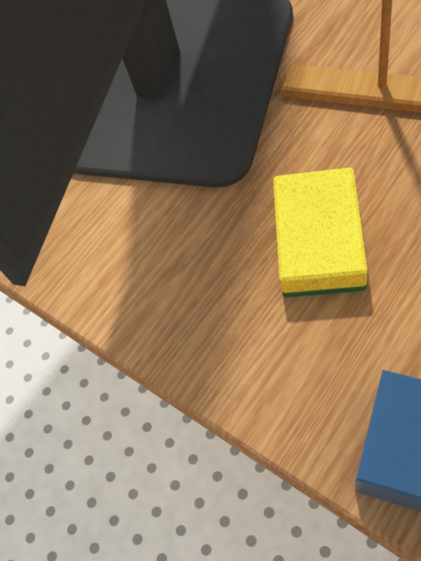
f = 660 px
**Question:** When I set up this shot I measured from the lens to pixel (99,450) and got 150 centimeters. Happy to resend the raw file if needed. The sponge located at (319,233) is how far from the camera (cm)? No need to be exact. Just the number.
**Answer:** 59

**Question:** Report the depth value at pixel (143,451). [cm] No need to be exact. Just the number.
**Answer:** 148

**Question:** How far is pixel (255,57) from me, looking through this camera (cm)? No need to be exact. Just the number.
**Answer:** 75

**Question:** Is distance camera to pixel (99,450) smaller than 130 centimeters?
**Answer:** No

